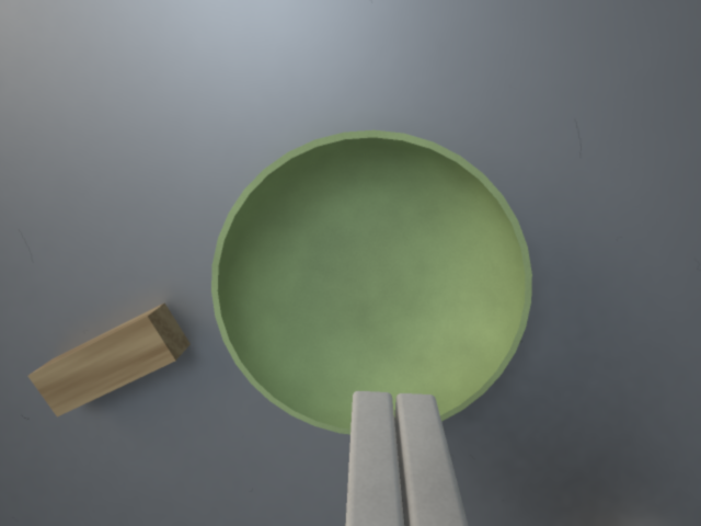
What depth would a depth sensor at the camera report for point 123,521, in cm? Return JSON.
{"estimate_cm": 30.7}
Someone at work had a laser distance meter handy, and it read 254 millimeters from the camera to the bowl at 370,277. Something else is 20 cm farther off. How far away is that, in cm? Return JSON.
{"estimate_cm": 45.4}
